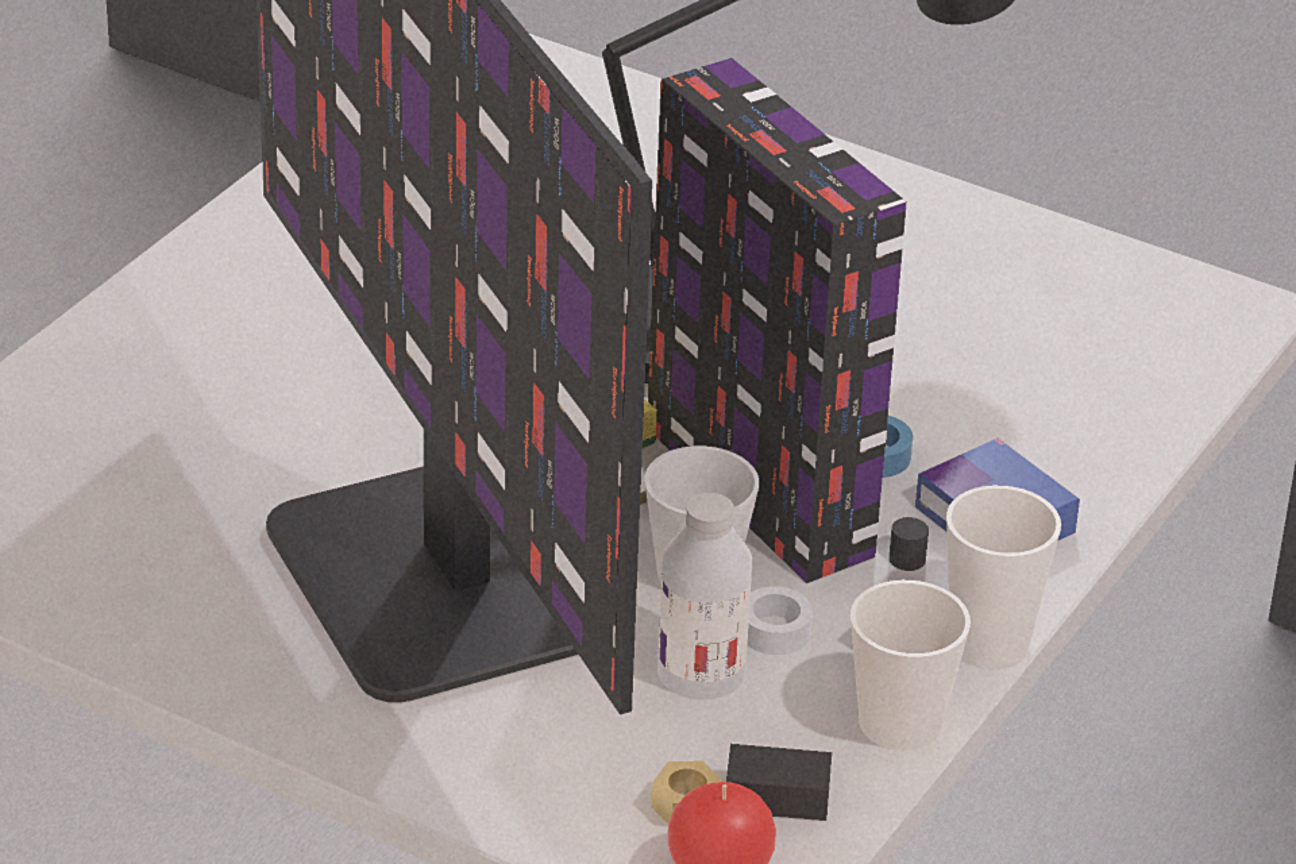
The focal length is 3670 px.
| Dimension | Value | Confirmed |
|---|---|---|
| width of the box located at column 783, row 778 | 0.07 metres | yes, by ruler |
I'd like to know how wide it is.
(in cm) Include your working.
Physical size ~ 7.0 cm (your figure)
There's nothing to calculate: the width is 7.0 cm.
